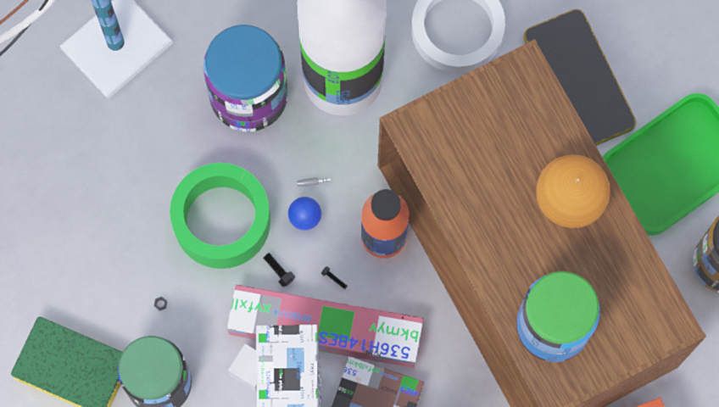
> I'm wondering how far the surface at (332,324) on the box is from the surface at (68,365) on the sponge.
0.9 ft.
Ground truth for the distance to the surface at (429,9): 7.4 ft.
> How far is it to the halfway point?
3.7 ft.
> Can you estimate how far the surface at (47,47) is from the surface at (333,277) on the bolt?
1.3 ft.
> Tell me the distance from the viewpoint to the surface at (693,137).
7.3 ft.
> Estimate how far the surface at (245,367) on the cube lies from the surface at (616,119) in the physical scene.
1.6 ft.
